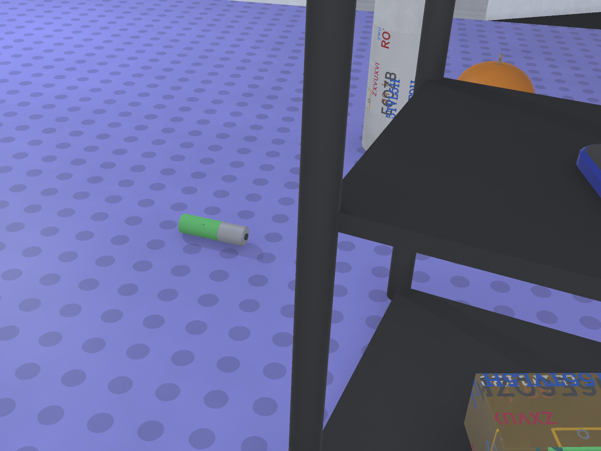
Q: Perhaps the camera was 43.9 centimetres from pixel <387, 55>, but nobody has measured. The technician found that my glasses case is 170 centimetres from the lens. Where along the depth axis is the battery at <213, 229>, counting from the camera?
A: Around 48.4 centimetres.
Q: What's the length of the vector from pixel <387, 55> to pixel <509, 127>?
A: That's roughly 27.6 centimetres.
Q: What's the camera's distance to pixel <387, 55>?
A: Looks like 56.7 centimetres.
